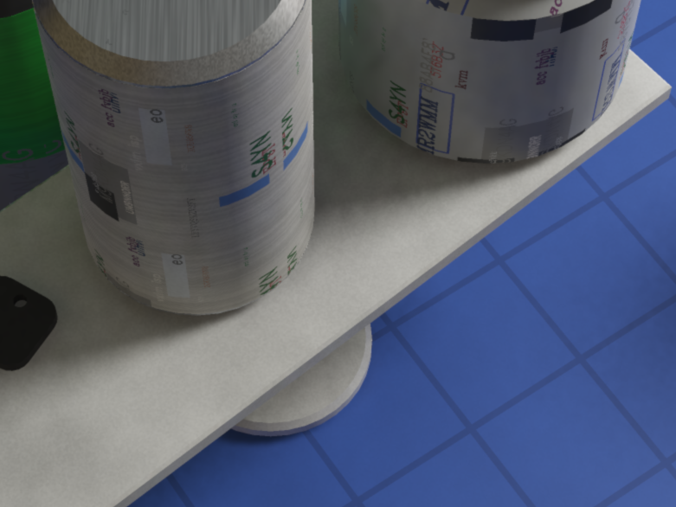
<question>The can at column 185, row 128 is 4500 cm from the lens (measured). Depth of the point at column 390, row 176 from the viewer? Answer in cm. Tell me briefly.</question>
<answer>The depth is 56.9 cm.</answer>
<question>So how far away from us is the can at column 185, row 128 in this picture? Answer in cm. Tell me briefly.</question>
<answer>Roughly 45.8 cm. The 4500 cm figure must have the wrong number or unit.</answer>
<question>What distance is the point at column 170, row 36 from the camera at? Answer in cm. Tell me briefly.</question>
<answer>Roughly 44.4 cm from the viewpoint.</answer>
